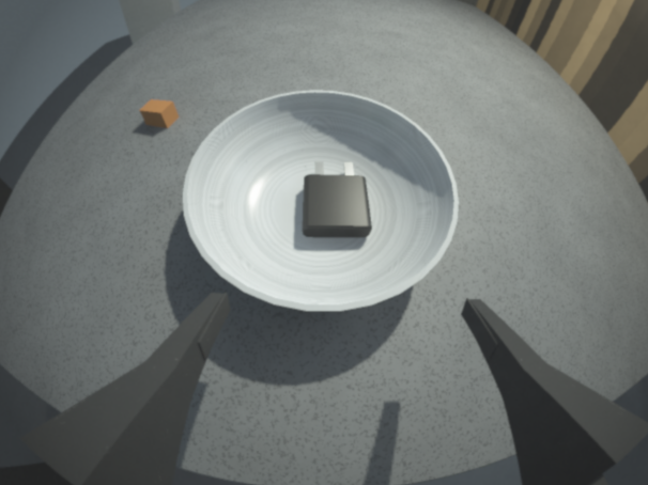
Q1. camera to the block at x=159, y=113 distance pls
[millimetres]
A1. around 213 mm

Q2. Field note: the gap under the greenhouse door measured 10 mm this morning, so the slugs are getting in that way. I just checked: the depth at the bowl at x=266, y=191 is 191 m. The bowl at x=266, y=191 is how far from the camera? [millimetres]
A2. That 191 m doesn't fit this picture. I'd estimate 191 mm.

